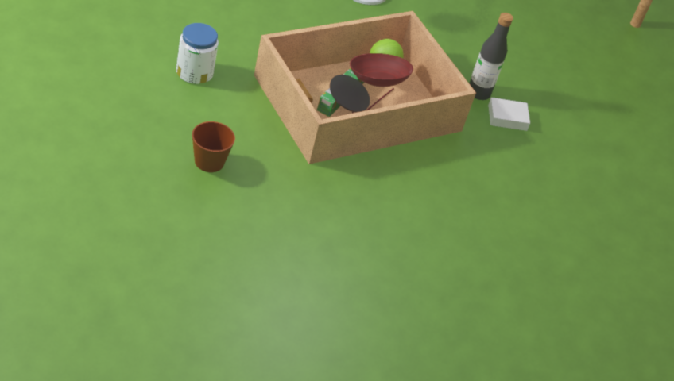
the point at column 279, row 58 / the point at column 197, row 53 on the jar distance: 0.18 meters.
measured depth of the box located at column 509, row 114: 2.85 meters.
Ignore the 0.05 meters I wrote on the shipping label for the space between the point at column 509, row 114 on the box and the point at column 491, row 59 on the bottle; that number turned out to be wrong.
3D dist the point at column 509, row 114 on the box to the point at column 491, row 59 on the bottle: 0.14 meters.
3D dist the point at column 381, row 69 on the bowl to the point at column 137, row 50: 0.56 meters.
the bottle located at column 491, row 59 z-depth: 2.82 meters.
